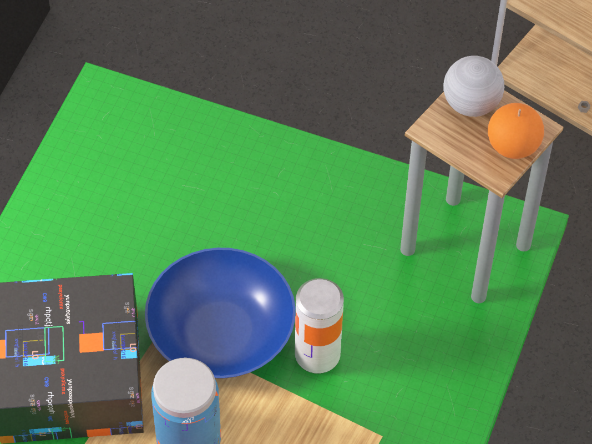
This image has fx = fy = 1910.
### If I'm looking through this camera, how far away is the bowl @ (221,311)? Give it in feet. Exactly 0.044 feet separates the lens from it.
That 0.044 feet doesn't fit this picture. I'd estimate 7.4 feet.

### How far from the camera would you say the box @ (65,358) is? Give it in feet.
7 feet, roughly.

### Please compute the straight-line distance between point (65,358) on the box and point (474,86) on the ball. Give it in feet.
1.8 feet

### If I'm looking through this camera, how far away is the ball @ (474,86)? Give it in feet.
That's 6.8 feet.

